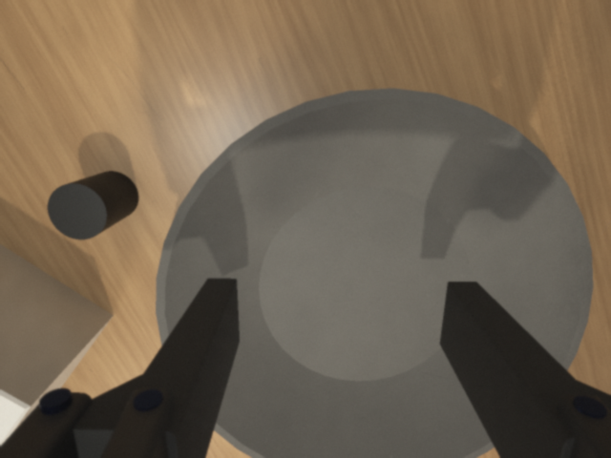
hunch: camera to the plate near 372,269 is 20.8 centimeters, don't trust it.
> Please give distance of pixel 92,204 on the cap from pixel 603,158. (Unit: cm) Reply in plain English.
About 17.4 centimeters.
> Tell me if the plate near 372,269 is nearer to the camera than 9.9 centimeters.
no
